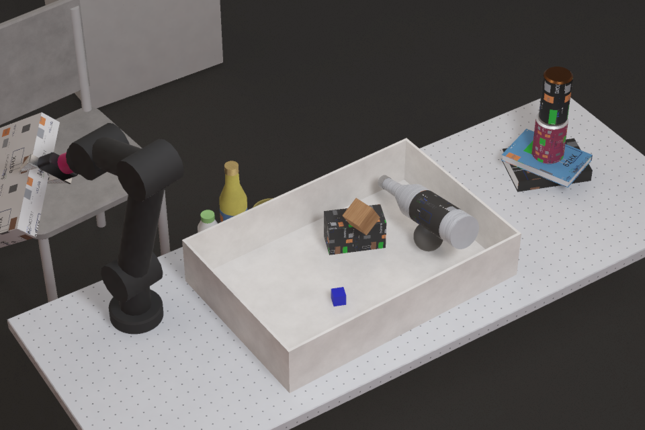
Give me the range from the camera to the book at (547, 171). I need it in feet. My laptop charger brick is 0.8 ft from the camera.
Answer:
11.6
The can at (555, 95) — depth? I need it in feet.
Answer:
11.3
